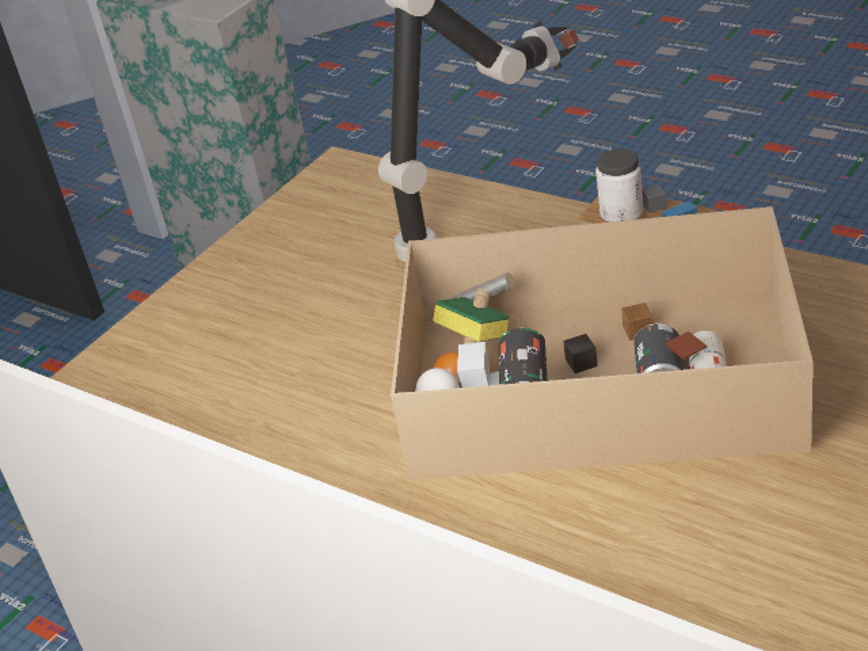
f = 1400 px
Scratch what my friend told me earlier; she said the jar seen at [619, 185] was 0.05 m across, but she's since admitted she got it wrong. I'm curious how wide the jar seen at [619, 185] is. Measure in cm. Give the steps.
Distance ≈ 238.0 cm
Opposite edges: (598, 186), (640, 183)
Apparent span = √((640 − 598)² + (186 − 183)²) = 42 px
Real span = distance × apparent span ÷ focal length = 238.0 × 42 ÷ 1400 = 7.1 cm
